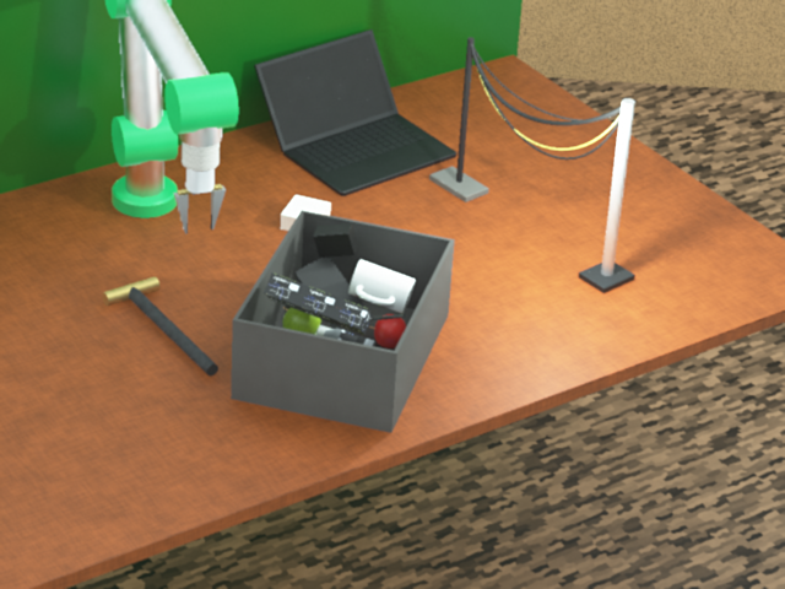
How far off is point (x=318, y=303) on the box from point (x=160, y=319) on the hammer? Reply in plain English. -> Straight-line distance, point (x=160, y=319) on the hammer to point (x=318, y=303) on the box: 0.39 m.
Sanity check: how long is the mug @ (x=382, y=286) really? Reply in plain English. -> The true length of the mug @ (x=382, y=286), not its pixel size, is 0.11 m.
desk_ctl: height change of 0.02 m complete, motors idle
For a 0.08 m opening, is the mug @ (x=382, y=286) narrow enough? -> yes
